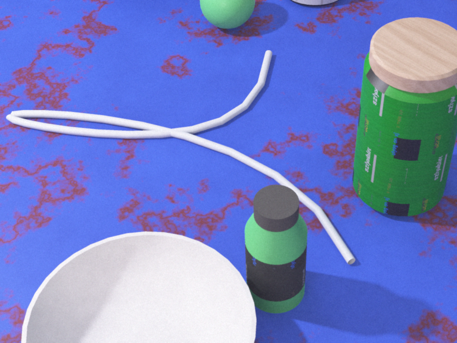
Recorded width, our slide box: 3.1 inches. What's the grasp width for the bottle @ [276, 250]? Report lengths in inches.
1.6 inches
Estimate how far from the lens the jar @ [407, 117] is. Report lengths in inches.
23.6 inches
